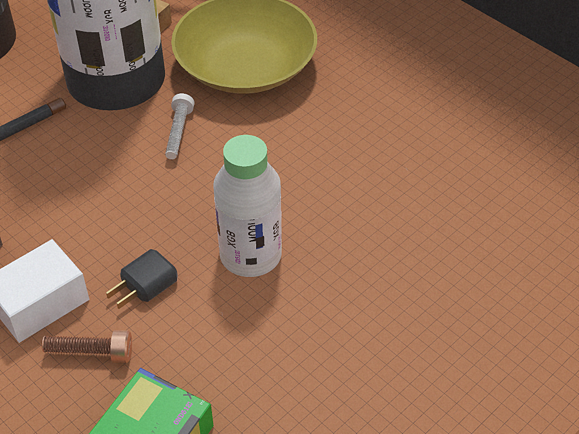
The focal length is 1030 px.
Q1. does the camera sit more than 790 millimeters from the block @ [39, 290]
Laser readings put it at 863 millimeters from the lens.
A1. Yes

